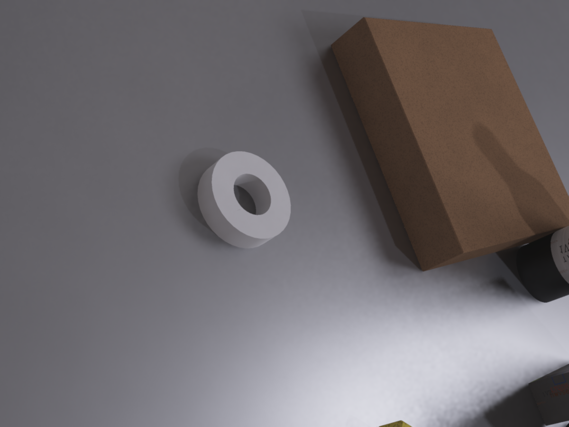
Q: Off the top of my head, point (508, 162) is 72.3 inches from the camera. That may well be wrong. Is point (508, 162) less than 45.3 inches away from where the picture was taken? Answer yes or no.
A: yes
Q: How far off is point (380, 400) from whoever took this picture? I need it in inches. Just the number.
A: 22.1
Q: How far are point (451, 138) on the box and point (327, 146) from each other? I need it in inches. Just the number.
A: 4.6
